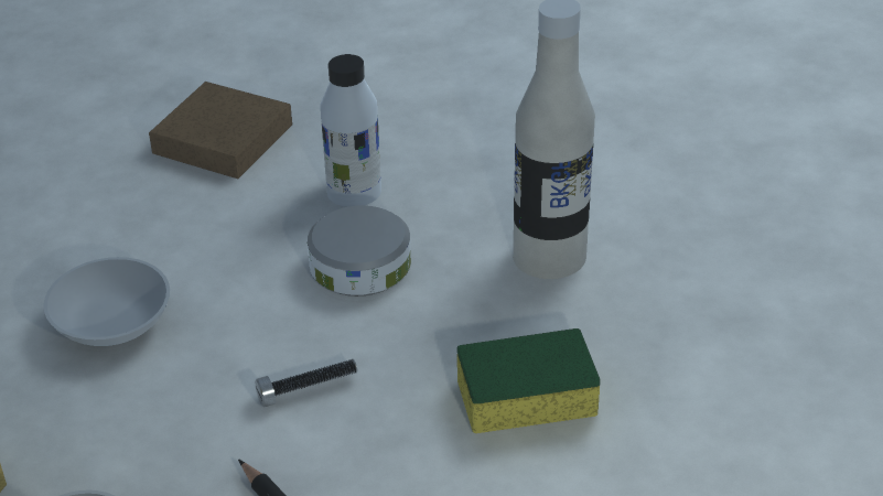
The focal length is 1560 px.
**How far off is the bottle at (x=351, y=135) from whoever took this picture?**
1317 mm

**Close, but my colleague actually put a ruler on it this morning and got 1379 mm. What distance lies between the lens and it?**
1379 mm

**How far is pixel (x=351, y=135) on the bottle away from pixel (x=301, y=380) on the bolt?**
259 mm

